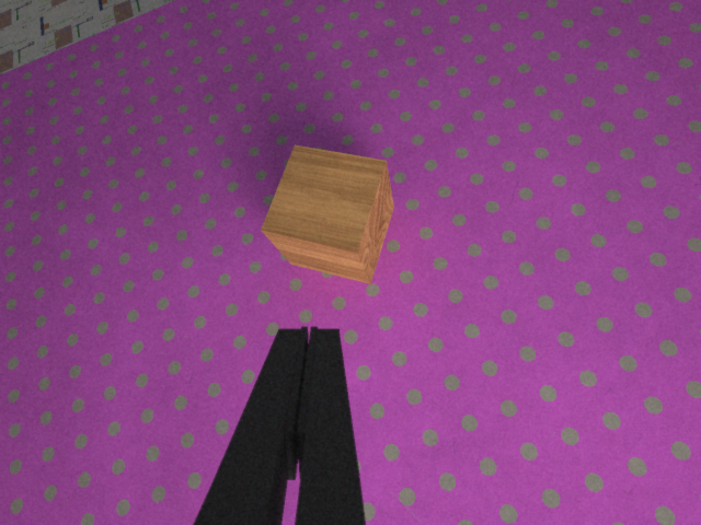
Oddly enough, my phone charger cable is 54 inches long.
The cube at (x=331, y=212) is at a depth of 8 inches.
